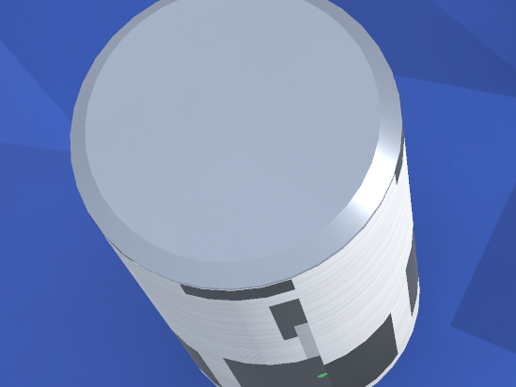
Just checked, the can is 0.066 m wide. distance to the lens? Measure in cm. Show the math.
Real span = 6.6 cm (given)
Opposite edges: (139, 283), (399, 97)
Span in pixels = sqrt((399 - 139)^2 + (283 - 97)^2) = 320 px
Focal length: about 1470 px
Depth = focal length * real span / span in pixels = 1470 * 6.6 / 320 = 30.3 cm
